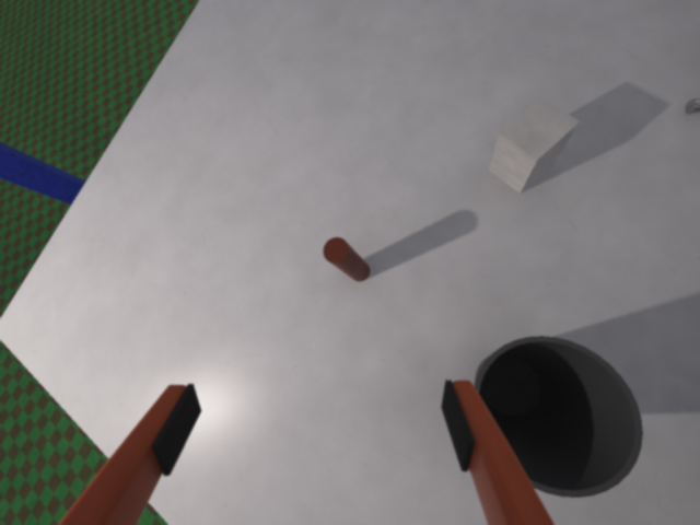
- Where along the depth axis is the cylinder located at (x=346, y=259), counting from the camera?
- 251 millimetres
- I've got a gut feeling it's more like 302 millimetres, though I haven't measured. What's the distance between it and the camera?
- 251 millimetres
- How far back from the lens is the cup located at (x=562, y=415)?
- 211 millimetres
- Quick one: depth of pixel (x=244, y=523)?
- 296 millimetres
